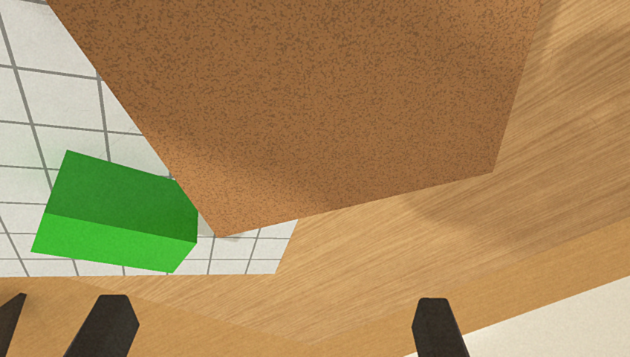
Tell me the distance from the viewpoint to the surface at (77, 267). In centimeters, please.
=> The surface at (77, 267) is at a depth of 35.2 cm.
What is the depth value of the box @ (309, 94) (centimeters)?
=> Relative to the camera, the box @ (309, 94) sits at a depth of 17.2 cm.
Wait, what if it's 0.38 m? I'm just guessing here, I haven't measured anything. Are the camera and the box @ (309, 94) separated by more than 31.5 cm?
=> no
